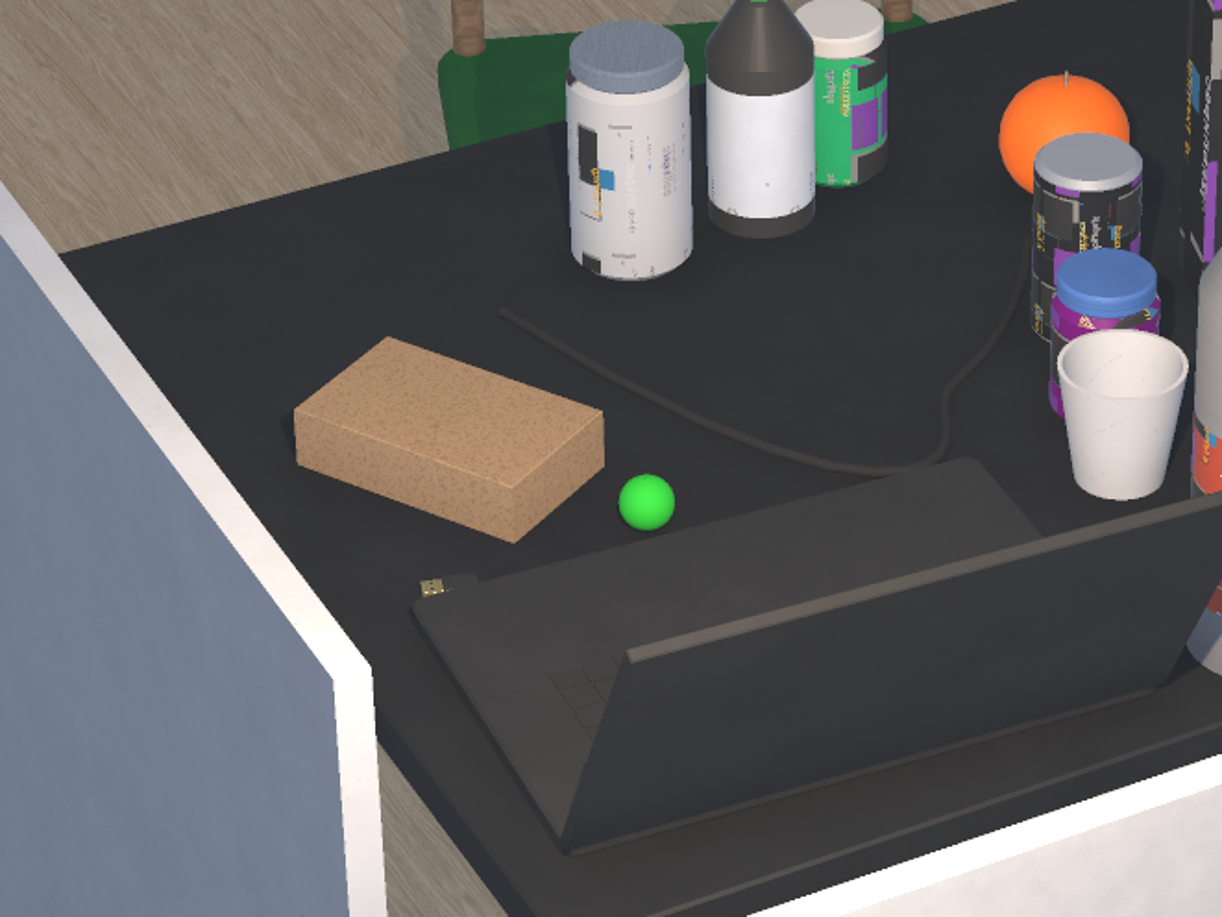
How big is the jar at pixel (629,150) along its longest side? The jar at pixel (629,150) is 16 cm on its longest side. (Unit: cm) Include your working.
Real span: about 16.0 cm (as stated)
Answer: 16.0 cm
